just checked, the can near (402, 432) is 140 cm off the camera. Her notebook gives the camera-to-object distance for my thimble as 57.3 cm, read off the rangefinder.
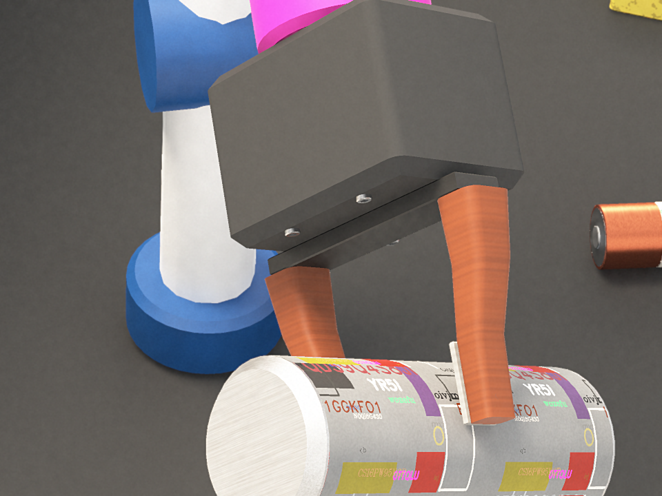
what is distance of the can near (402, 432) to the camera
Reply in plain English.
The camera is 140 cm from the can near (402, 432).

